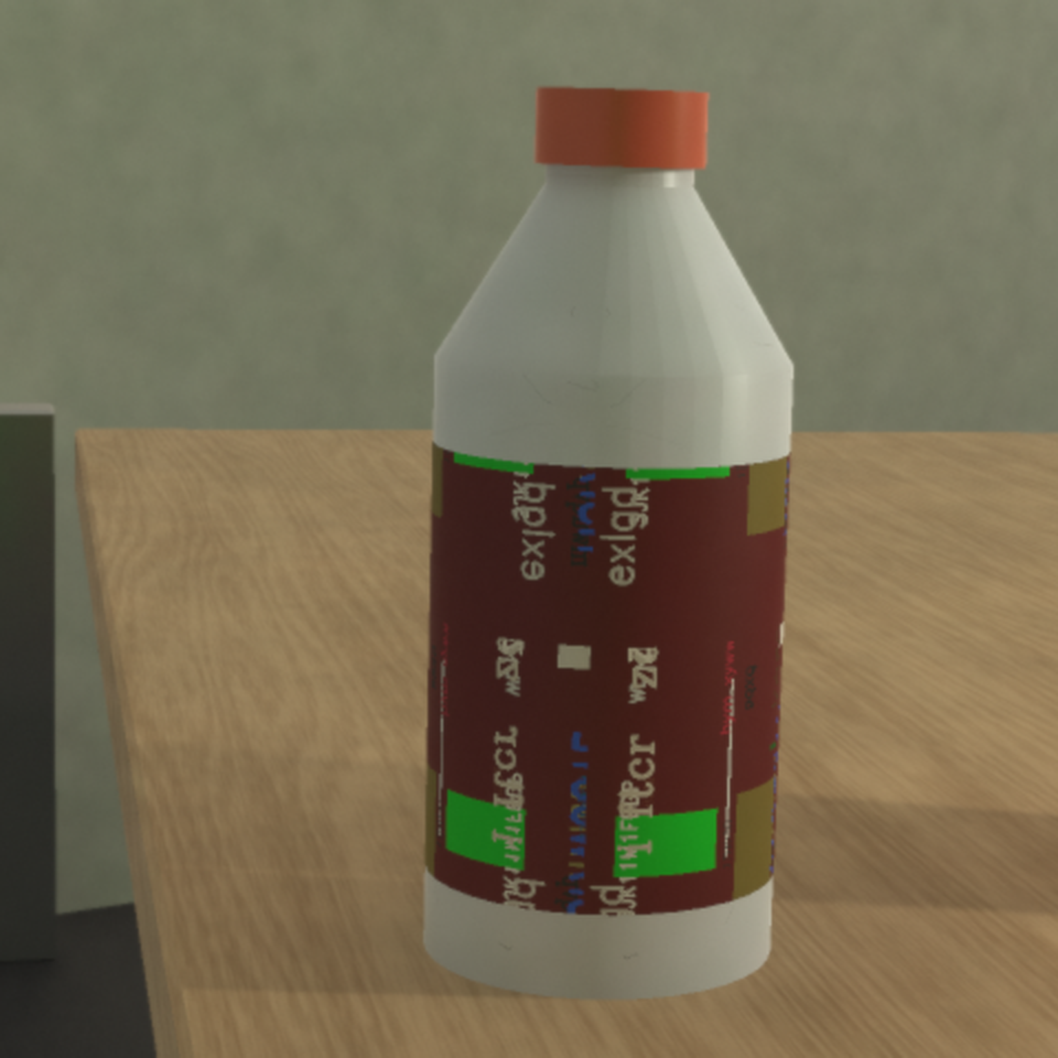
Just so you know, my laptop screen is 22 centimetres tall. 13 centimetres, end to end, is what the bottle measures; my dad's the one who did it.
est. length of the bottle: 13 centimetres
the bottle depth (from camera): 36 centimetres
